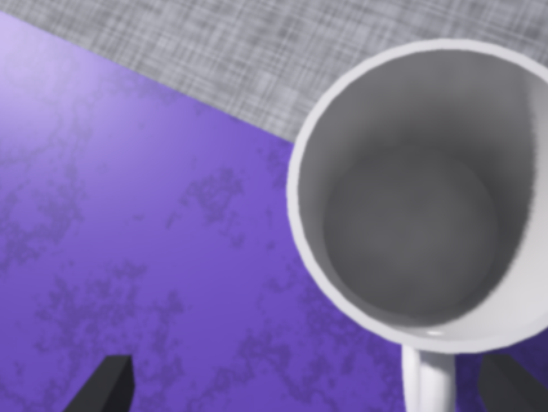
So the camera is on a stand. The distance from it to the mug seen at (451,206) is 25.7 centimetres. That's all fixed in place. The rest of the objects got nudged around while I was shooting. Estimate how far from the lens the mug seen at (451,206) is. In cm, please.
25.7
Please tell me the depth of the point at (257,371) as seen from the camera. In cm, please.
26.6
